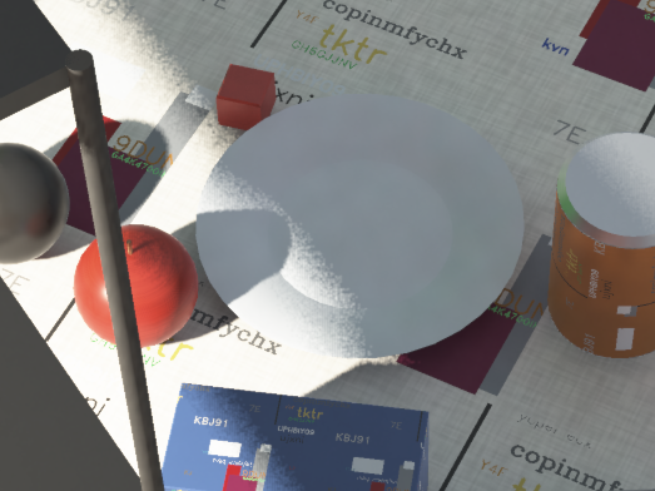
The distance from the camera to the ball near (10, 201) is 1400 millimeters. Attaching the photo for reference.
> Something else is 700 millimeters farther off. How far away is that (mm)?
2100 millimeters.
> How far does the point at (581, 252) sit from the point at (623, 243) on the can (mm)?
31 millimeters.
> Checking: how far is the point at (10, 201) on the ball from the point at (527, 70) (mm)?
355 millimeters.
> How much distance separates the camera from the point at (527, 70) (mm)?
1534 millimeters.
